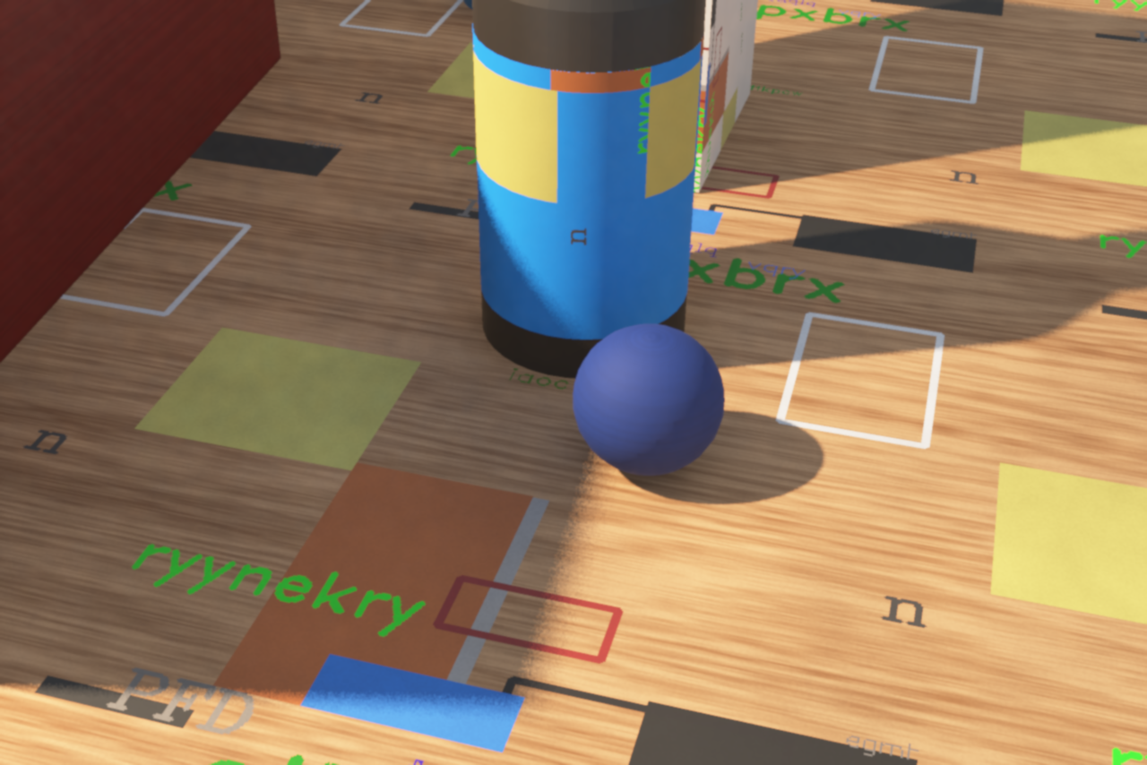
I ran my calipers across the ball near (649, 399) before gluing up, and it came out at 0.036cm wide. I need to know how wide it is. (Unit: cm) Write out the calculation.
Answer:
0.036cm can't be right, so I'll go by the picture.
Depth ≈ 40.1 cm
Endpoints: (595, 346), (702, 453)
Span in the image = √((702 − 595)² + (453 − 346)²) = 151 px
Focal length ≈ 1460 px
Actual span = depth × span in the image ÷ focal length = 40.1 × 151 ÷ 1460 = 4.1 cm
